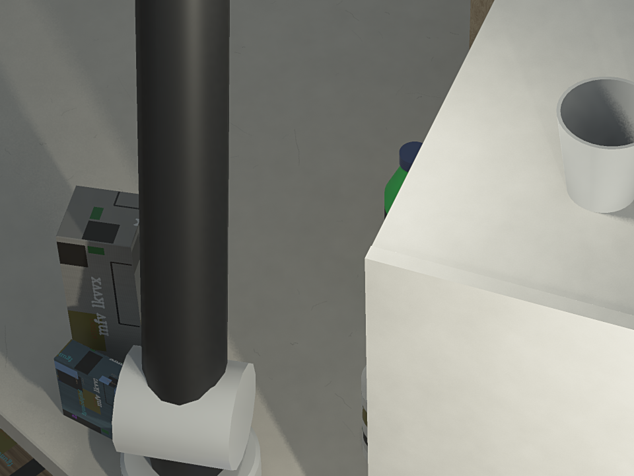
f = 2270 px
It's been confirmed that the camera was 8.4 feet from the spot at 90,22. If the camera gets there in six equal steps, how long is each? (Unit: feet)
1.4 feet
